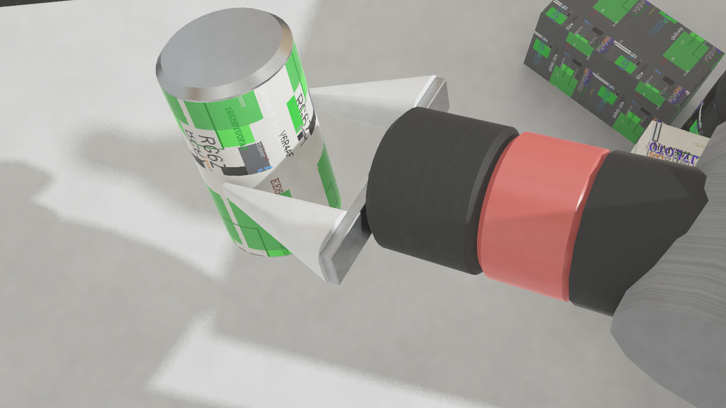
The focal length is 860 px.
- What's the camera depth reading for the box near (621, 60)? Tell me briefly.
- Estimated at 25.6 inches.
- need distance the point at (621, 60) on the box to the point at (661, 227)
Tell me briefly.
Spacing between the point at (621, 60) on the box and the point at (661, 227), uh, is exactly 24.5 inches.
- Using the given value, 24.5 inches.
